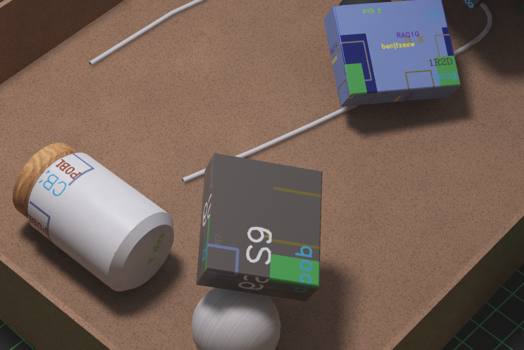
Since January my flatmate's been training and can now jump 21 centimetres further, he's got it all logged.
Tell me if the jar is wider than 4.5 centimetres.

yep

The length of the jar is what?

around 11.5 centimetres

